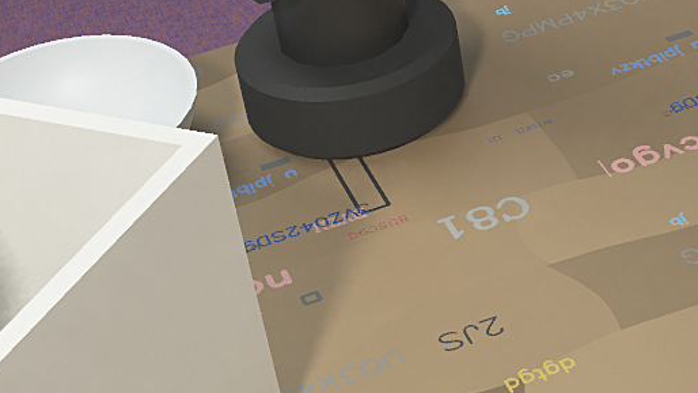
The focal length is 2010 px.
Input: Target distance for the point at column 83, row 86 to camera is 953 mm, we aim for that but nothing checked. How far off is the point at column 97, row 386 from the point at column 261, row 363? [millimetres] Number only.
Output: 91
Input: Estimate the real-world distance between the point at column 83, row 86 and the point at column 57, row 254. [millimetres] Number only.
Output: 193
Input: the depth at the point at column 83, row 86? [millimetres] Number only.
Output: 867
